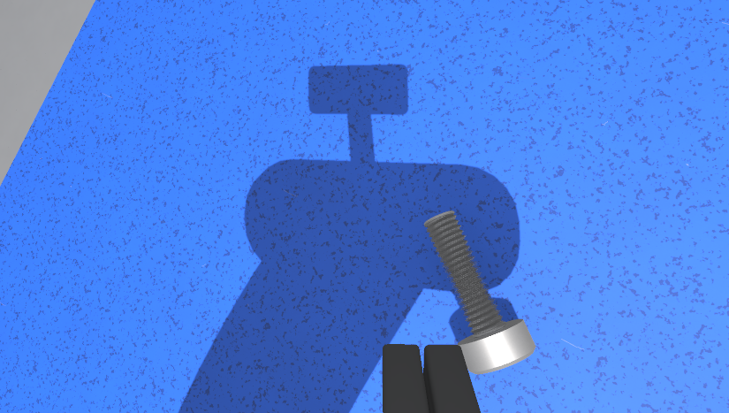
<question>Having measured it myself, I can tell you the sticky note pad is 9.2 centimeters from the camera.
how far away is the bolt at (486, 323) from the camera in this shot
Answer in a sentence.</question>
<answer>The bolt at (486, 323) sits 22.9 centimeters from the camera.</answer>
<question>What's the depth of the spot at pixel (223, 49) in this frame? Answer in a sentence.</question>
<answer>In camera coordinates, the spot at pixel (223, 49) has a depth of 33.9 centimeters.</answer>
